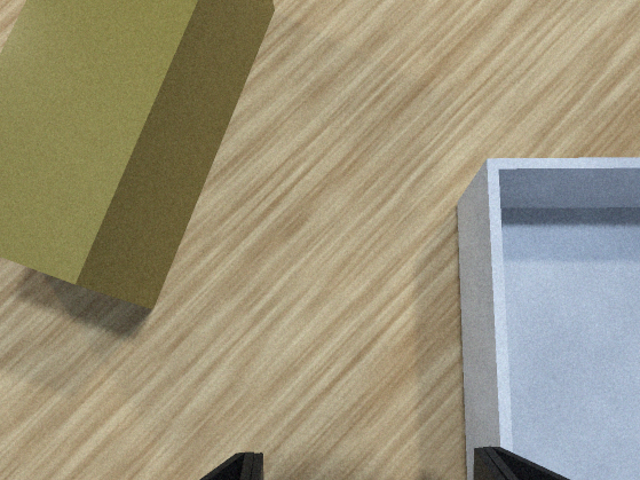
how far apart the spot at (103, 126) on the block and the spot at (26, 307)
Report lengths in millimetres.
89 millimeters
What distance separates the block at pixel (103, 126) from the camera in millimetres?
152 millimeters
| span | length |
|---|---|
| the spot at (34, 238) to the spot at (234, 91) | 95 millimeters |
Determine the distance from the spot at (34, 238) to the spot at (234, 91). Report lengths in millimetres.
95 millimeters
